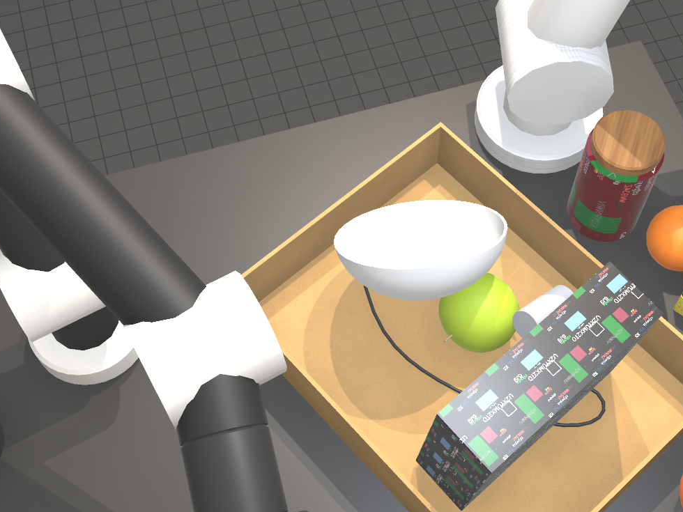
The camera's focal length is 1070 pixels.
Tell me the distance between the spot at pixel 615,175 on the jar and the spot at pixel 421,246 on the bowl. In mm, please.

210

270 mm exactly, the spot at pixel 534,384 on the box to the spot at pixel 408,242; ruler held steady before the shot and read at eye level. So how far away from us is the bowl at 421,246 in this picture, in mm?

1125

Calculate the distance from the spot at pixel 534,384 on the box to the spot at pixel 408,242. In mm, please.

270

